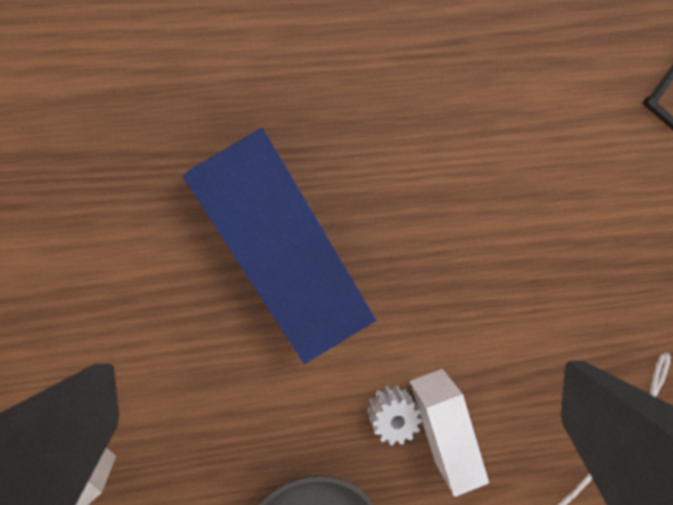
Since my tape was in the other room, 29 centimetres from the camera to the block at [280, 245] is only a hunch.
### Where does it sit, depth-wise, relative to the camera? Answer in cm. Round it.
It's roughly 28 centimetres from the lens.

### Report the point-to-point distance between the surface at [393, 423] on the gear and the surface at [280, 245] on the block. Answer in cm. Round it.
I get 13 centimetres.

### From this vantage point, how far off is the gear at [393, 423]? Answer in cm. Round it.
Maybe 34 centimetres.

